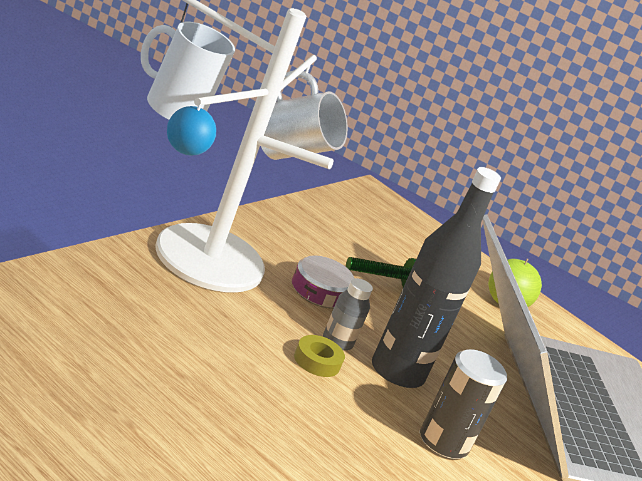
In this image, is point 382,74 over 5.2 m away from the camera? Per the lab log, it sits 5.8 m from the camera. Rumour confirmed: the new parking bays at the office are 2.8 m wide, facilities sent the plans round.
yes
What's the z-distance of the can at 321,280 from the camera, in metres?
Depth: 2.22 m.
